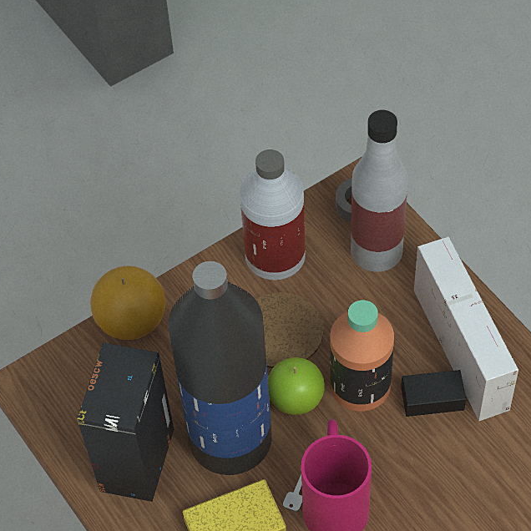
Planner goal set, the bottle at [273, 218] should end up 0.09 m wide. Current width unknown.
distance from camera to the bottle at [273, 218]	1.54 m
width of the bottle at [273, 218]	0.07 m
